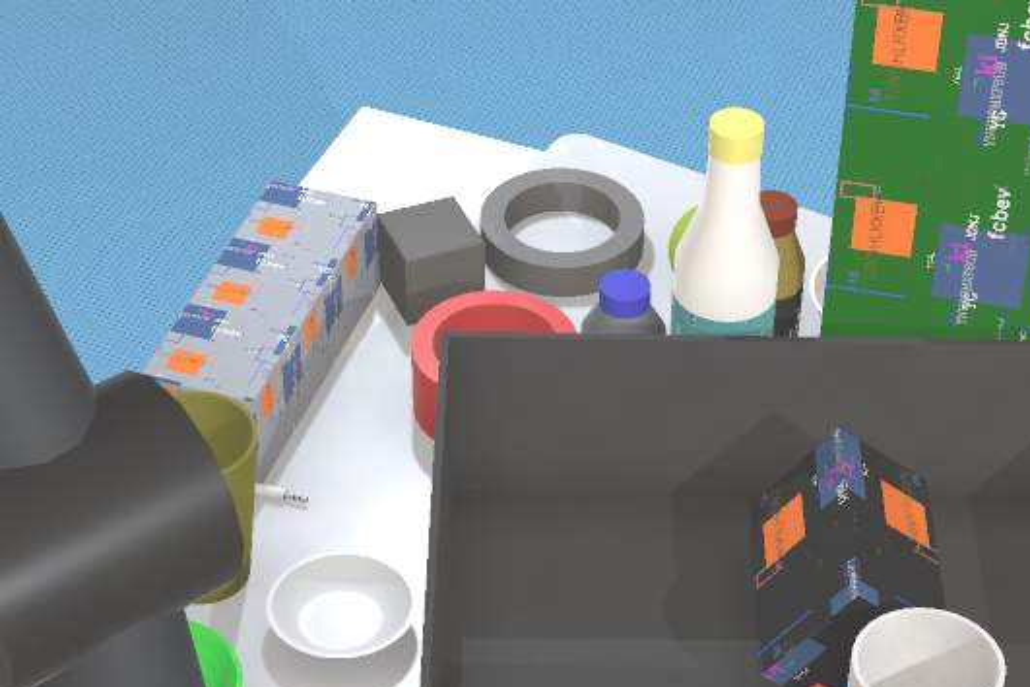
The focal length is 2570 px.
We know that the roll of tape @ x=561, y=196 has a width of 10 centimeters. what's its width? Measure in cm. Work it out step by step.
Real size = 10.0 cm, as given
No estimate is needed, so the answer is 10.0 cm.
